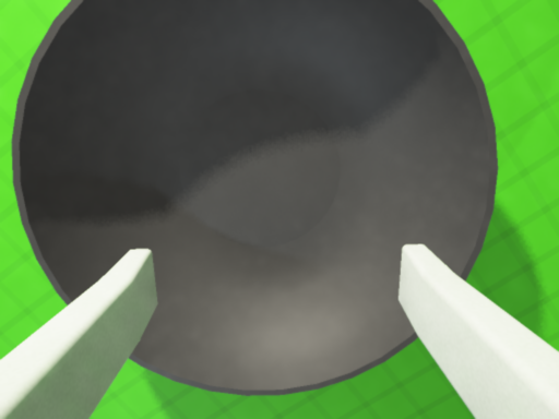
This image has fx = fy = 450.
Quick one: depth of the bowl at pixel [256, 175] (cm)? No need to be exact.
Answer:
Around 22 cm
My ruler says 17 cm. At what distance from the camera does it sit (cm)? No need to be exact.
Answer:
17 cm
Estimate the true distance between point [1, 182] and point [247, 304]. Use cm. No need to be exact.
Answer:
Around 11 cm
